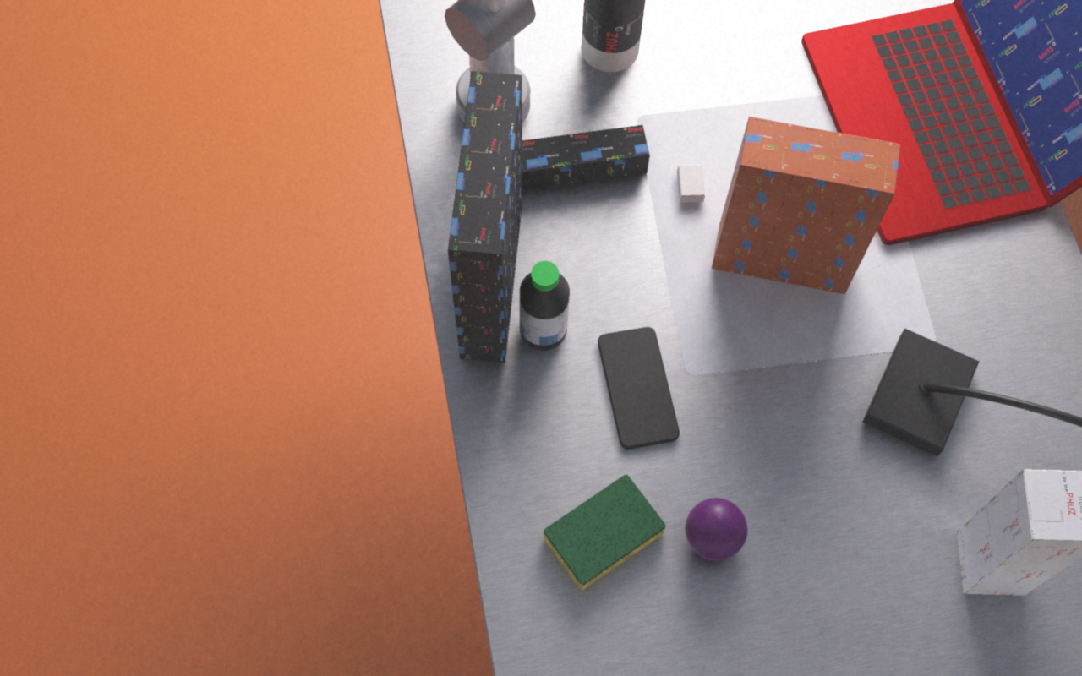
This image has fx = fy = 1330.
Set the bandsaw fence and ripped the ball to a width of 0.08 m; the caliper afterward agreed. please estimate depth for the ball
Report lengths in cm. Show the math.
True span = 8.0 cm (given)
Edges: (694, 506), (738, 551)
Apparent span = sqrt((738 - 694)^2 + (551 - 506)^2) = 63 px
Distance = focal length * true span / apparent span = 1330 * 8.0 / 63 = 168.9 cm
